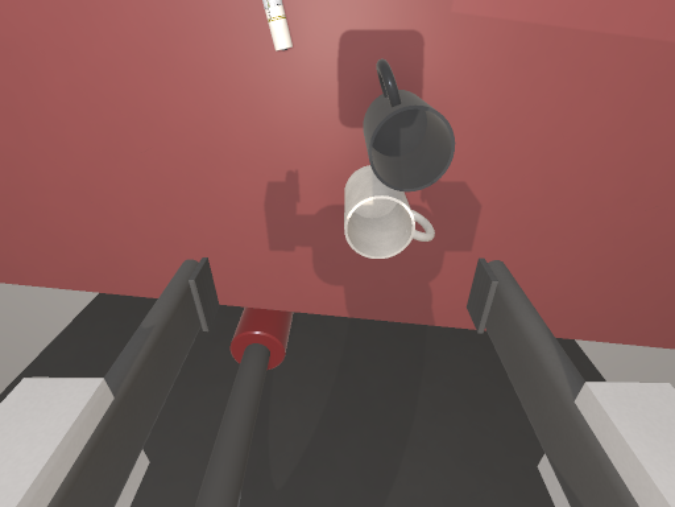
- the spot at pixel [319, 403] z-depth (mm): 648
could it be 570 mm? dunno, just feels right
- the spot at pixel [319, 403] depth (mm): 648
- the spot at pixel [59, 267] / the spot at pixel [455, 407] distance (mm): 707
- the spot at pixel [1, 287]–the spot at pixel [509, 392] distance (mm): 2061
